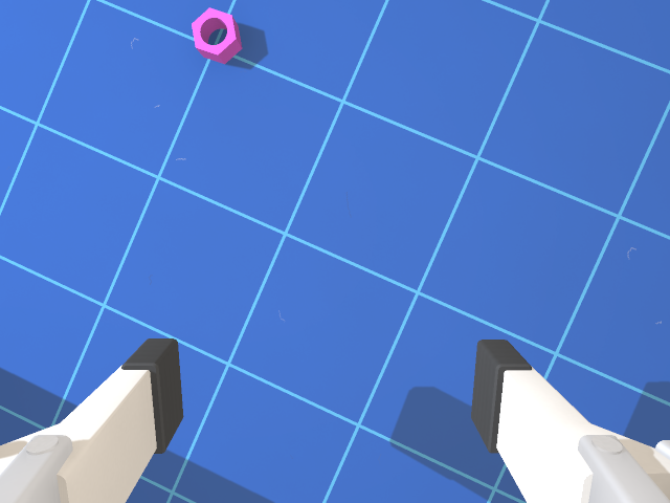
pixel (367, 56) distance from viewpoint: 176 mm
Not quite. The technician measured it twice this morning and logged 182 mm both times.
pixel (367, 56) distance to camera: 182 mm
